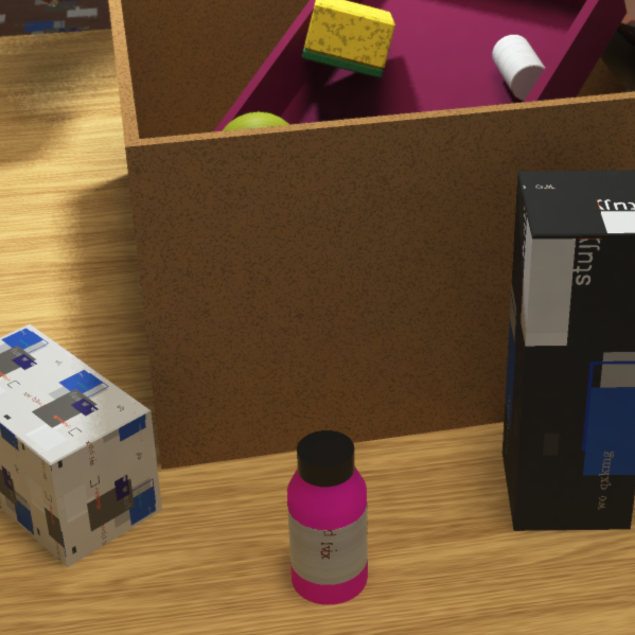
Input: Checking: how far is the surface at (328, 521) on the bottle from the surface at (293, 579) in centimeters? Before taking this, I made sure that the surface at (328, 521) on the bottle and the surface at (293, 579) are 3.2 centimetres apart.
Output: The distance from the surface at (328, 521) on the bottle to the surface at (293, 579) is 3.2 centimetres.
